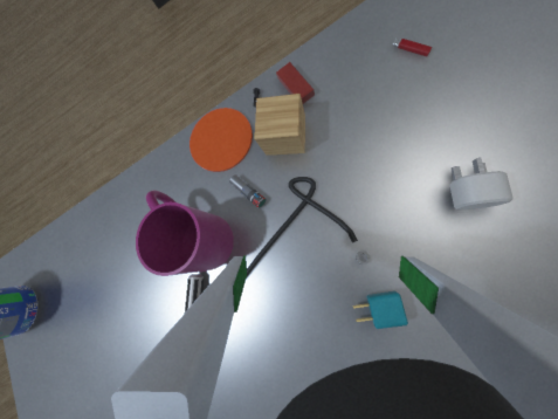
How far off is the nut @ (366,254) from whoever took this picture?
around 26.3 cm
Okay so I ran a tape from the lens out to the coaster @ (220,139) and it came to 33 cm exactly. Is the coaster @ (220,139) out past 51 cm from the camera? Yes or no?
no
